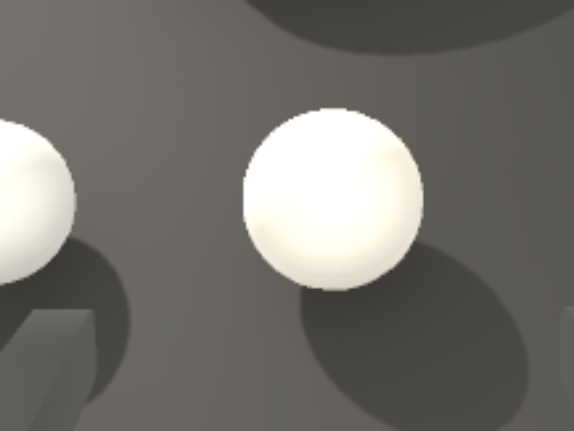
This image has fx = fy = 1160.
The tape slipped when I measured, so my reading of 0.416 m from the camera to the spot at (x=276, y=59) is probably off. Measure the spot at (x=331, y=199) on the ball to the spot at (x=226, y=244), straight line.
0.053 m.
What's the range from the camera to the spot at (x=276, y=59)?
0.334 m.
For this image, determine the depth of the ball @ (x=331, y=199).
0.236 m.
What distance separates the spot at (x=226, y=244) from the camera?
0.282 m.
